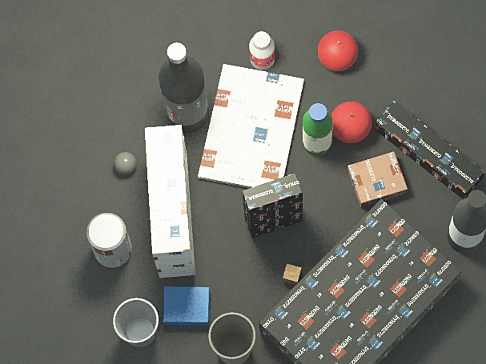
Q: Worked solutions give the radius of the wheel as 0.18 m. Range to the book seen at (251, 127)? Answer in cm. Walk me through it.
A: Actual size ≈ 14.7 cm
Edge pixels: (211, 120), (292, 137)
Size in the image = √((292 - 211)² + (137 - 120)²) = 83 px
Focal length ≈ 1760 px
Depth = focal length · actual size / size in the image = 1760 · 14.7 / 83 = 311.7 cm
